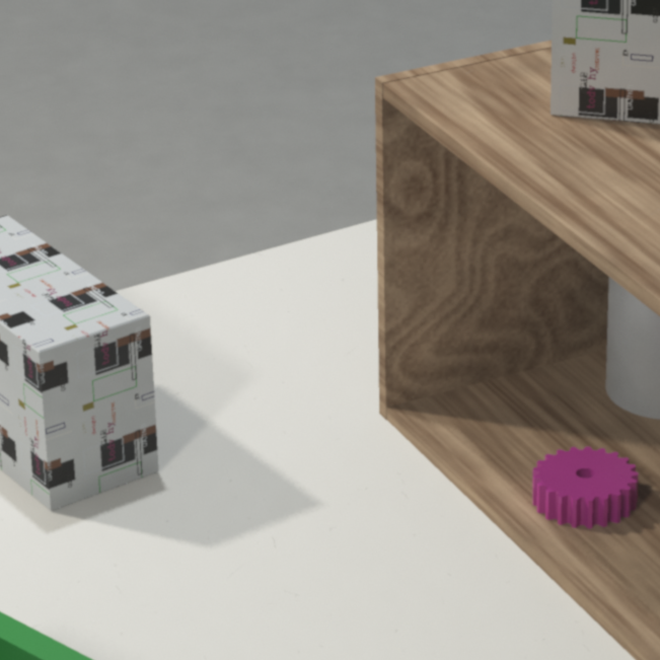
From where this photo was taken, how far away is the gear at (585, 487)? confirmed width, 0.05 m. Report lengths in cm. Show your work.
Actual size ≈ 5.0 cm (from the question)
Endpoints: (532, 485), (637, 489)
Apparent size = √((637 − 532)² + (489 − 485)²) = 105 px
Focal length ≈ 3030 px
Distance = focal length × actual size ÷ apparent size = 3030 × 5.0 ÷ 105 = 144.3 cm
